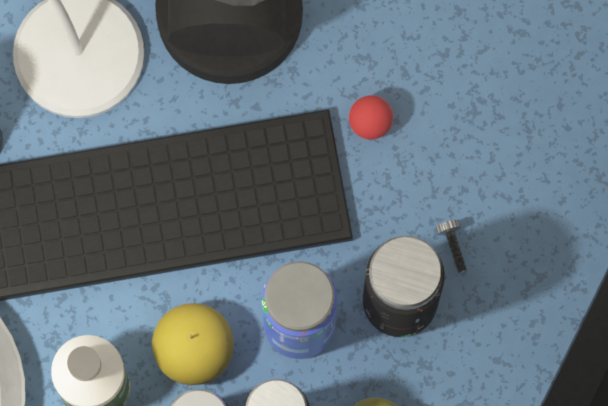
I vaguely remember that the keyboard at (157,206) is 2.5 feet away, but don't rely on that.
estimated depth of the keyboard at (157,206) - 8.3 feet
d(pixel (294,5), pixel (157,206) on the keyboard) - 0.8 feet
